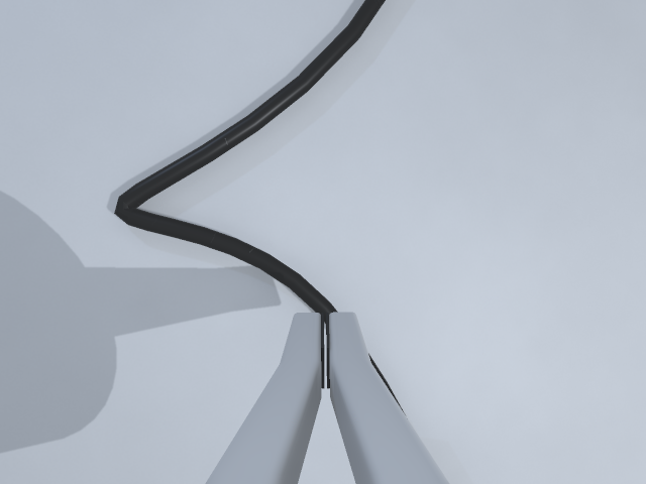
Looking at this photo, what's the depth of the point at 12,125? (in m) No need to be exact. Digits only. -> 0.13
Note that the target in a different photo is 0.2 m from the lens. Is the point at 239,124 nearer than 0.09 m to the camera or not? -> No.
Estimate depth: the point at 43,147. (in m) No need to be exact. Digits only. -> 0.13
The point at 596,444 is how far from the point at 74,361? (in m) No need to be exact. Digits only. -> 0.23
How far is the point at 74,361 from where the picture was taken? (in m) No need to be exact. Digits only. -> 0.13
